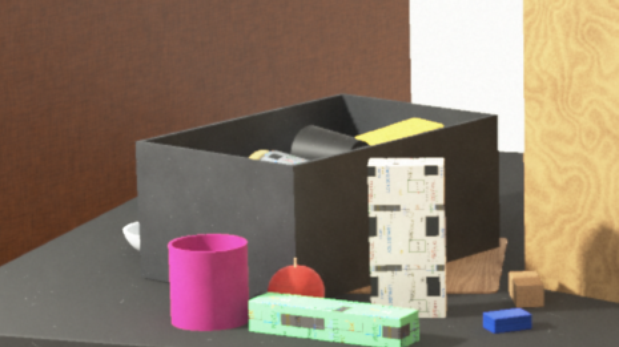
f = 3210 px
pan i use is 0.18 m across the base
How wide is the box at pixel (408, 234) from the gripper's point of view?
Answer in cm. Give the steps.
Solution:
Distance ~ 369.6 cm
Opposite edges: (370, 238), (445, 237)
Span in pixels = sqrt((445 - 370)**2 + (238 - 237)**2) = 75 px
Physical span = distance * span in pixels / focal length = 369.6 * 75 / 3210 = 8.6 cm
